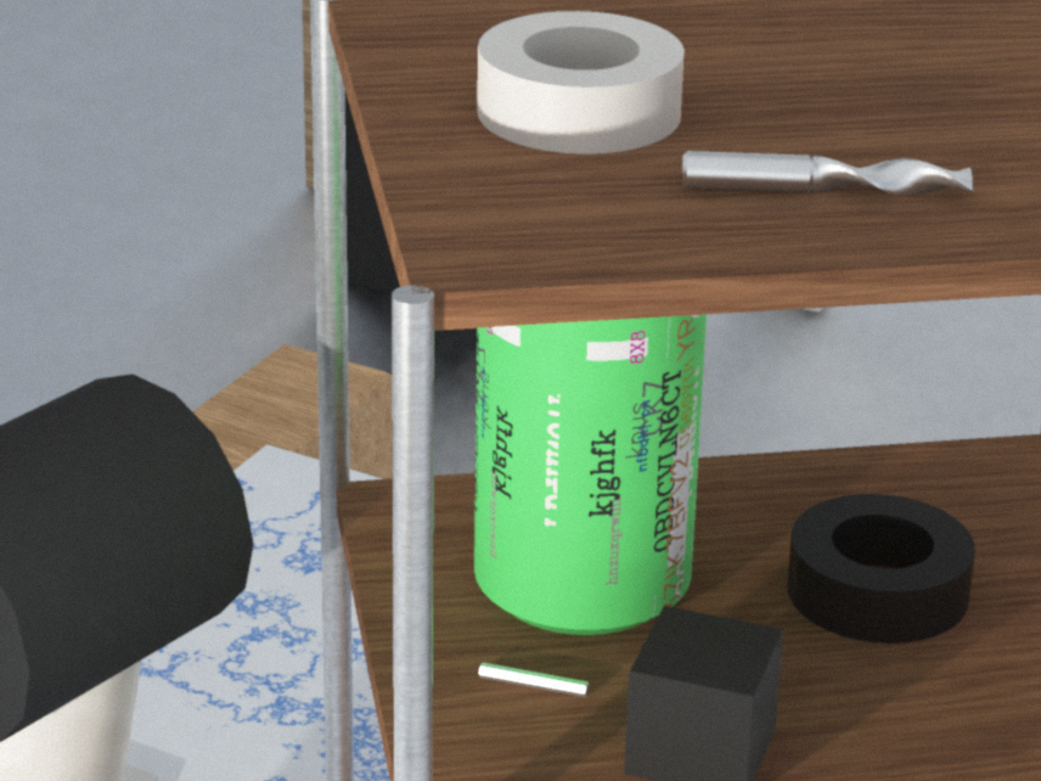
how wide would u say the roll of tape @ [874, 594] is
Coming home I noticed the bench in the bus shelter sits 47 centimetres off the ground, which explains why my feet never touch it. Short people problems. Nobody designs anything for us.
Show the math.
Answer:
Distance ≈ 82.2 cm
Edge pixels: (789, 558), (971, 578)
Size in pixels = √((971 − 789)² + (578 − 558)²) = 183 px
Focal length ≈ 2660 px
Real size = distance × size in pixels / focal length = 82.2 × 183 / 2660 = 5.7 cm
